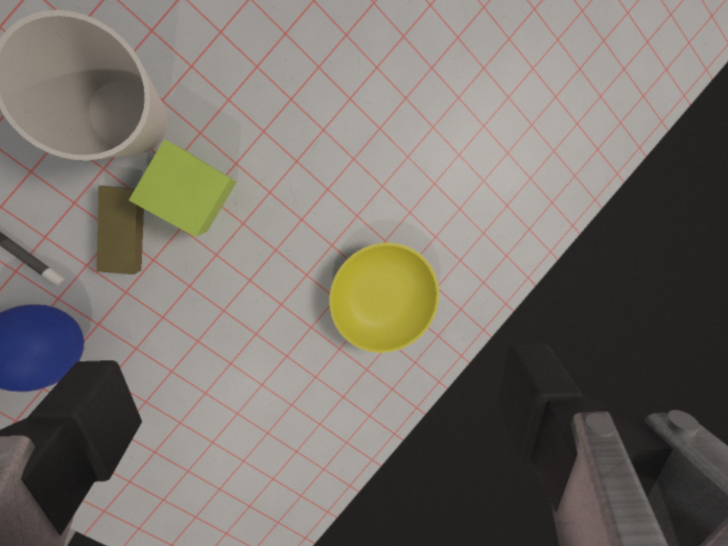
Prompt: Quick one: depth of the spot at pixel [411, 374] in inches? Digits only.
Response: 16.5

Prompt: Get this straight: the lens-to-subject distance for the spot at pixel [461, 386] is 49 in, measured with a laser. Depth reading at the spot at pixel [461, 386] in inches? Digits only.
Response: 49

